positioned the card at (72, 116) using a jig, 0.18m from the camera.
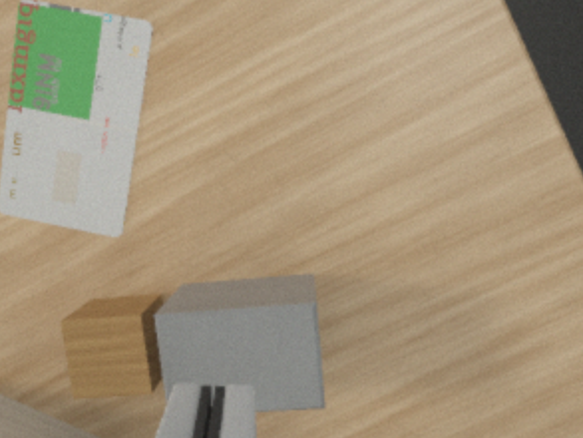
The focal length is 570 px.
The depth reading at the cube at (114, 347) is 0.164m.
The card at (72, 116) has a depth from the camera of 0.18m.
